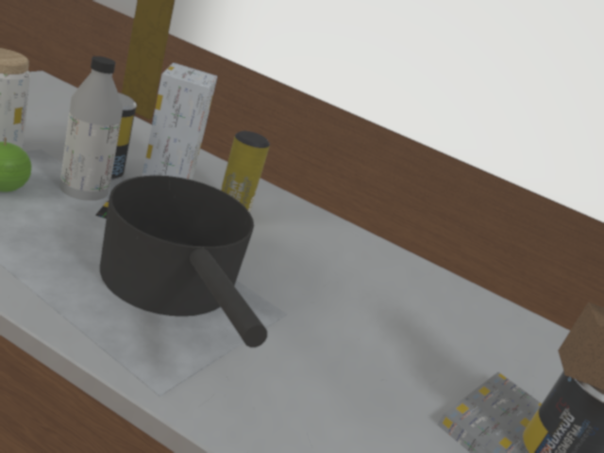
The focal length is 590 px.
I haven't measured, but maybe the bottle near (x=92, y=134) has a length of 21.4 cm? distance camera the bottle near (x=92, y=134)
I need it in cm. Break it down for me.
Real size: about 19.7 cm
Endpoints: (84, 199), (103, 57)
Apparent size = sqrt((103 - 84)^2 + (199 - 57)^2) = 143 px
Distance = focal length * real size / apparent size = 590 * 19.7 / 143 = 81.3 cm
